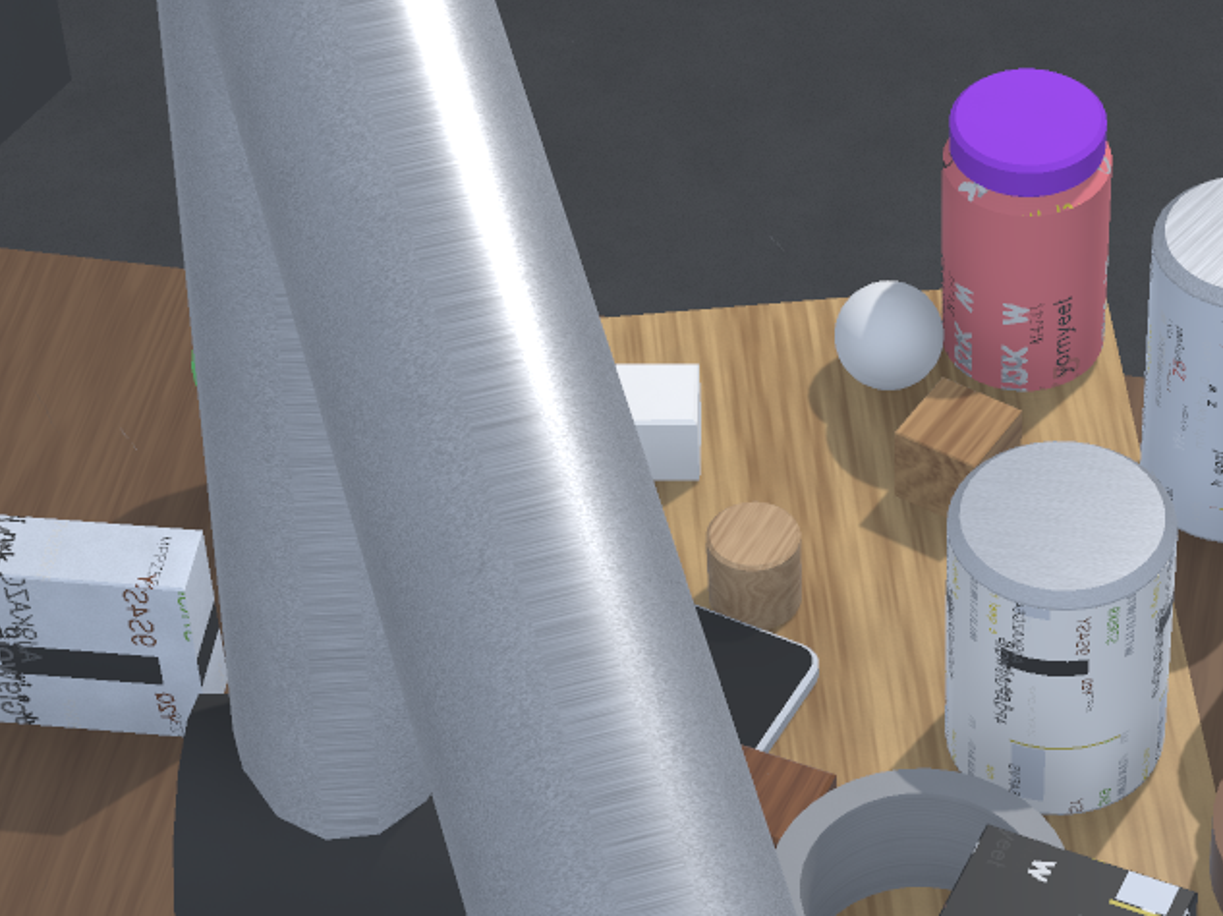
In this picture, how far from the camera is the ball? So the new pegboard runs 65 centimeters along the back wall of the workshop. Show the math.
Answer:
Real size ≈ 3.8 cm
Edge pixels: (835, 335), (941, 335)
Size in pixels = 941 - 835 = 106 px
Focal length ≈ 4280 px
Depth = focal length × real size / size in pixels = 4280 × 3.8 / 106 = 153.4 cm
